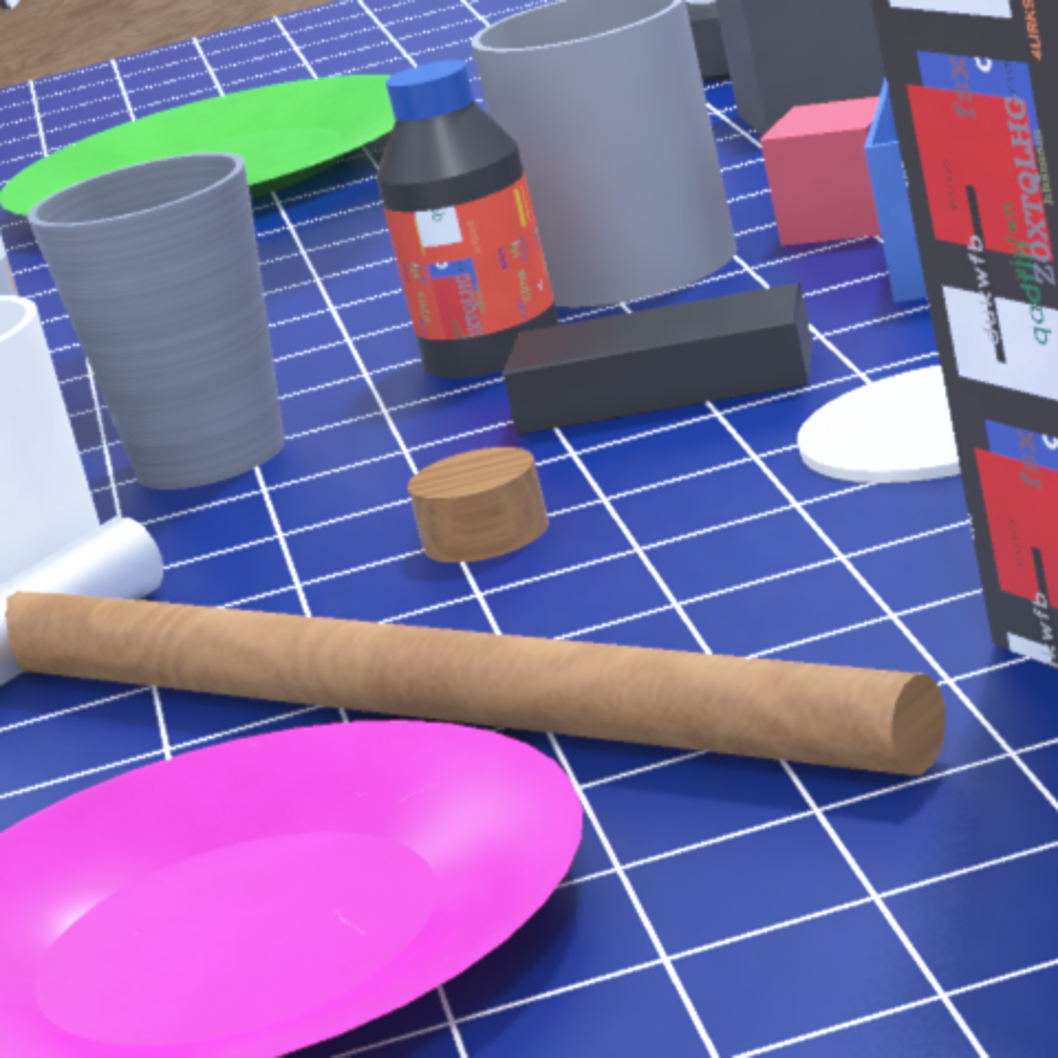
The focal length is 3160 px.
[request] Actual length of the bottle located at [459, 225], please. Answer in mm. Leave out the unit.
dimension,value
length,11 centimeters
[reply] 110
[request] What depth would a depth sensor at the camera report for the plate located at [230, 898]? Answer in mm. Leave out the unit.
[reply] 769
